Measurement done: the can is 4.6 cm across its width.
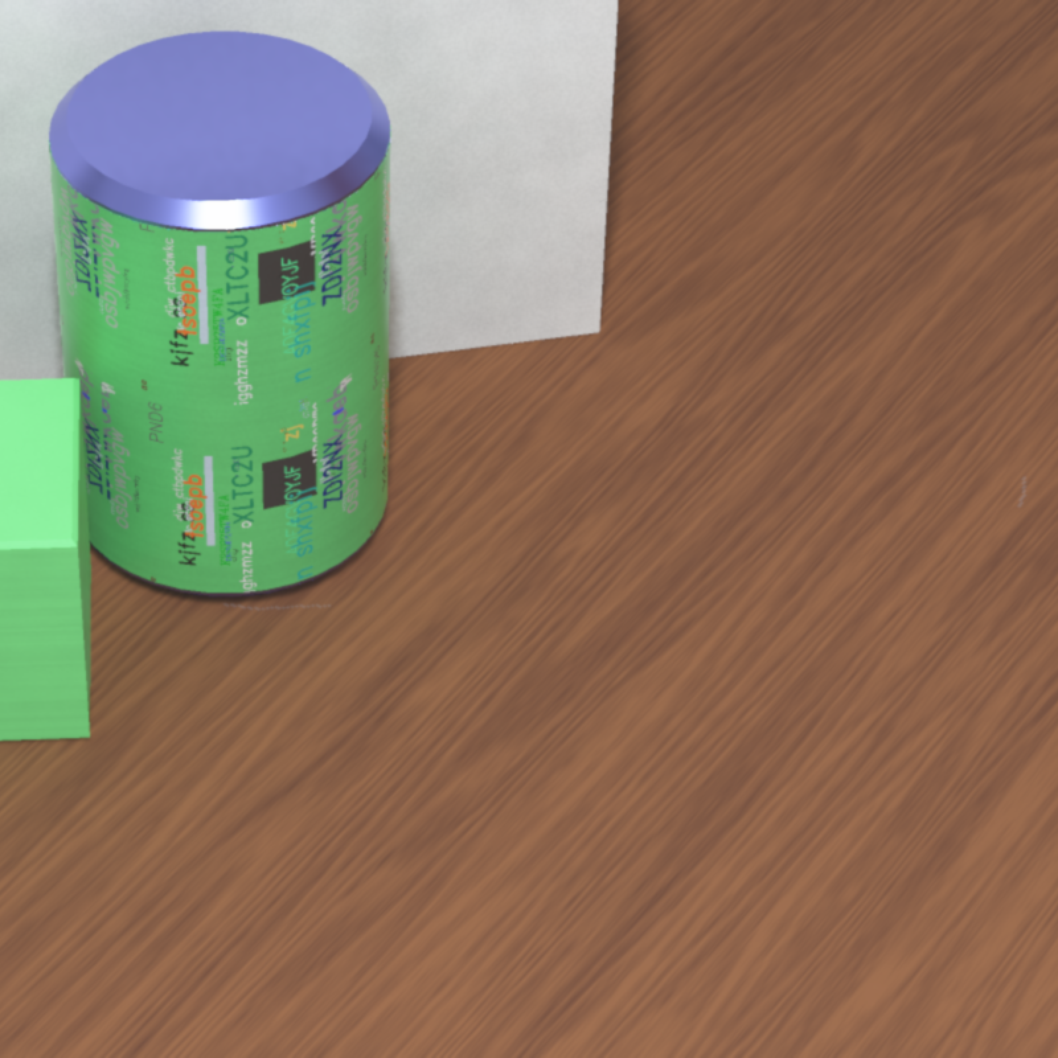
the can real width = 4.6 cm
